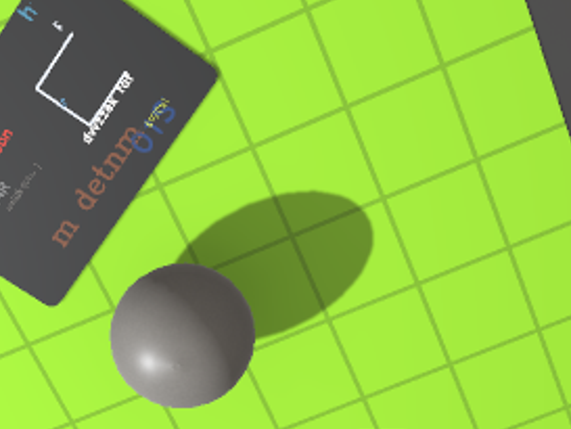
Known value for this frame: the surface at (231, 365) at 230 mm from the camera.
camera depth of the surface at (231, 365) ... 230 mm
